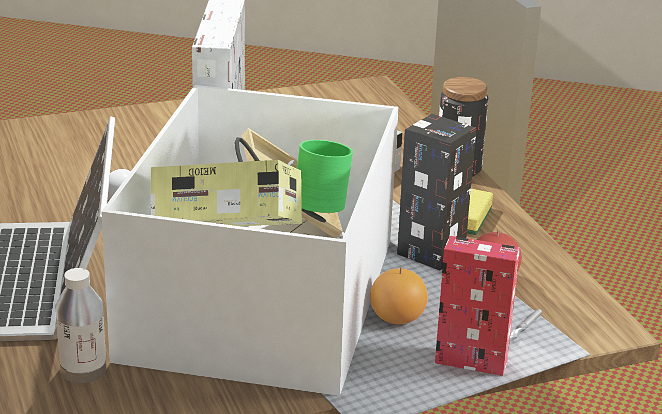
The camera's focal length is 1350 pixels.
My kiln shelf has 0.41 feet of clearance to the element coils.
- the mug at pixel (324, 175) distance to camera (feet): 5.7
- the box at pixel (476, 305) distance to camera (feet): 5.6
